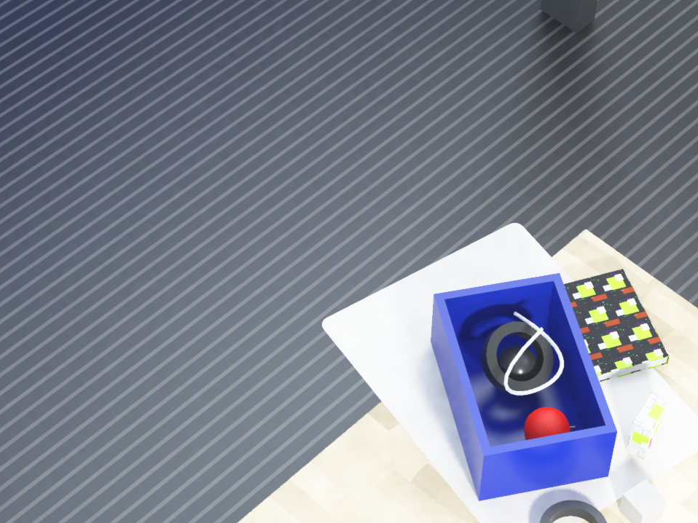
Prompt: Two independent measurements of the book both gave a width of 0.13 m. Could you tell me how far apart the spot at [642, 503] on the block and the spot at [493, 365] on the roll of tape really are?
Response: 0.36 m.

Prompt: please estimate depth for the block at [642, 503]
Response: 3.28 m.

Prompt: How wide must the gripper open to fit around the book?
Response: 0.13 m.

